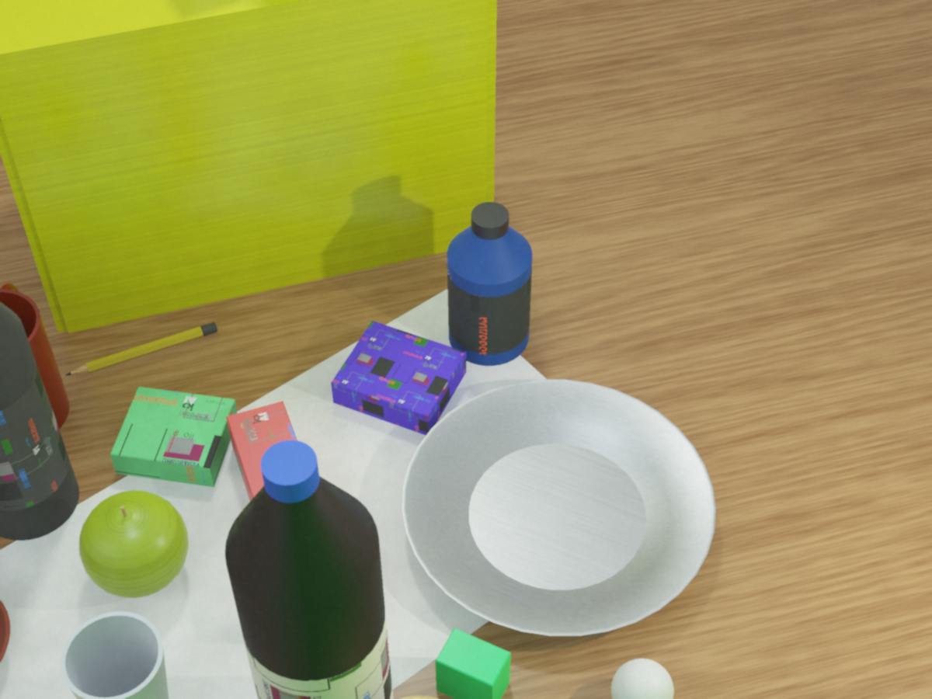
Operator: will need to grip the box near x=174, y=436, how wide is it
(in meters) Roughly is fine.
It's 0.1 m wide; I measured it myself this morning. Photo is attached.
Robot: 0.1 m
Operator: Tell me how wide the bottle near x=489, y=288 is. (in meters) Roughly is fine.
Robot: 0.08 m
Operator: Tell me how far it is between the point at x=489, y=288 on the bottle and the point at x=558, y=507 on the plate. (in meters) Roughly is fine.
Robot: 0.21 m
